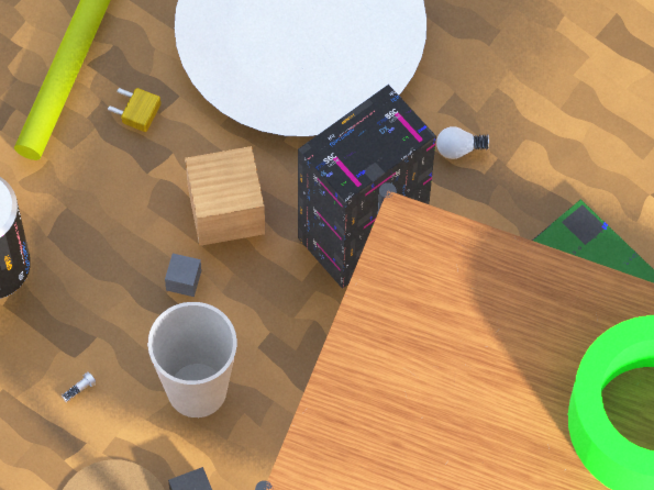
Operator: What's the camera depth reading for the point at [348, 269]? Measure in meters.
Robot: 2.17m
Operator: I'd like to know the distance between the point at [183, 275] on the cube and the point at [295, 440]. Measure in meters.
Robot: 0.5m
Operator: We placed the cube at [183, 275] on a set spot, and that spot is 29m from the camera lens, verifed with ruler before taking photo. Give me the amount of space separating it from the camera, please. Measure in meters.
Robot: About 2.18m, going by the photo. Is 29m a typo?
